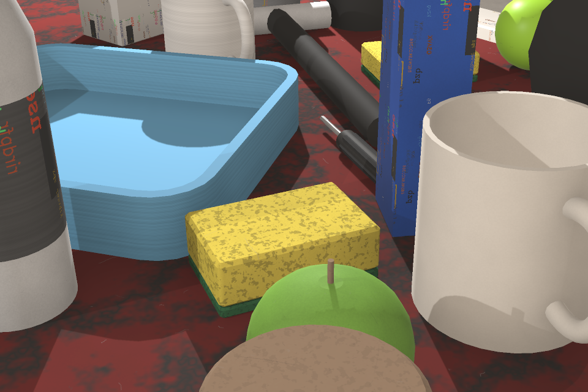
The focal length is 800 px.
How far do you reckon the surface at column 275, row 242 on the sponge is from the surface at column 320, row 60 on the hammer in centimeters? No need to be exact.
about 30 centimetres
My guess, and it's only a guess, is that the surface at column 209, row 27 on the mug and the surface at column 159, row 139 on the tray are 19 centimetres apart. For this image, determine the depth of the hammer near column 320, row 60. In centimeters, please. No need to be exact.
about 66 centimetres
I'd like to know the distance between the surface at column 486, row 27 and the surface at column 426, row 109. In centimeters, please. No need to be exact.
about 126 centimetres
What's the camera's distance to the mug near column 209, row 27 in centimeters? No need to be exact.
about 65 centimetres
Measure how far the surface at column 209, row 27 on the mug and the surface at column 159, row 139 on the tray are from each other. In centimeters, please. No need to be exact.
about 12 centimetres
